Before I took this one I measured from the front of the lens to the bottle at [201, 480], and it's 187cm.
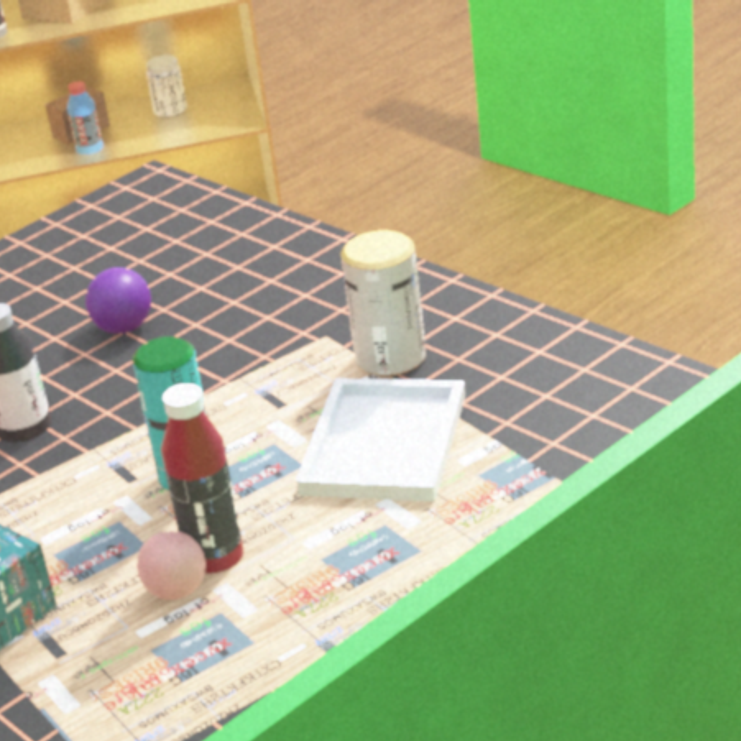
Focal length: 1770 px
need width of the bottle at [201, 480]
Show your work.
Distance = 187.0 cm (from the question)
Endpoints: (167, 485), (229, 472)
Span in pixels = √((229 − 167)² + (485 − 472)²) = 63 px
True span = distance × span in pixels / focal length = 187.0 × 63 / 1770 = 6.7 cm
